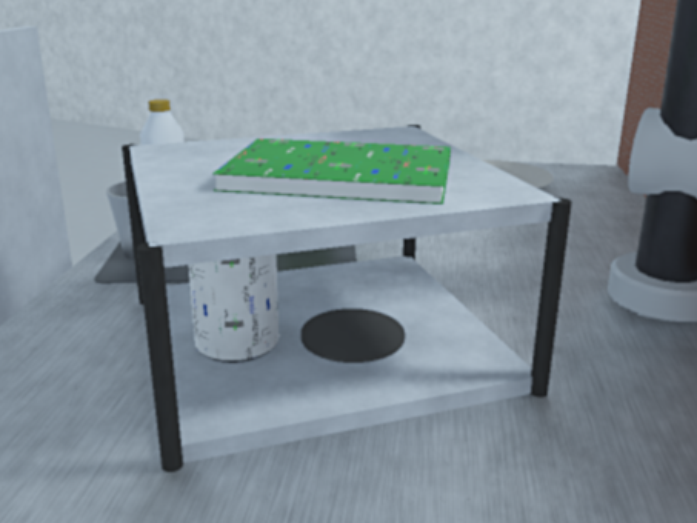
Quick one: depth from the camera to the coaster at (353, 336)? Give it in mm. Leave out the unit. 642
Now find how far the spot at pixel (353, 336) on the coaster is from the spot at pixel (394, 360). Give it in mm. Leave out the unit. 50
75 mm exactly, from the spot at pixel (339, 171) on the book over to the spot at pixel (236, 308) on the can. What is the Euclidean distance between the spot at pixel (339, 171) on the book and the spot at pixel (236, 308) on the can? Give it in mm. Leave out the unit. 75
